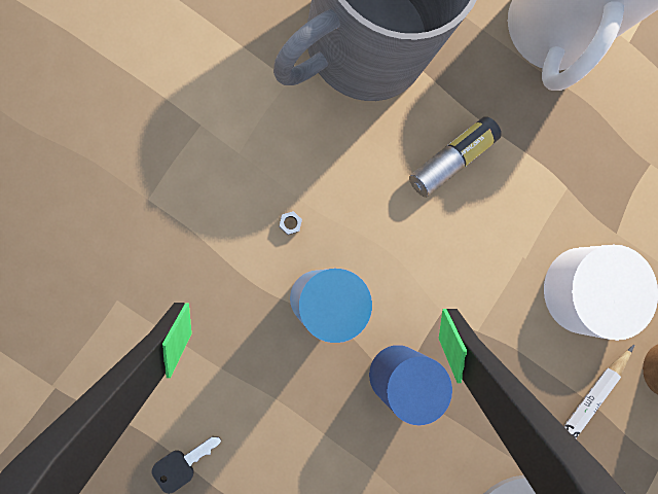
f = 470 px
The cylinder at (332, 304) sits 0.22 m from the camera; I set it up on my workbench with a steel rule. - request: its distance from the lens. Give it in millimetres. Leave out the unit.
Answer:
220
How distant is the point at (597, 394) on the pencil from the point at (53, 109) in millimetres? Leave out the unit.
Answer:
387
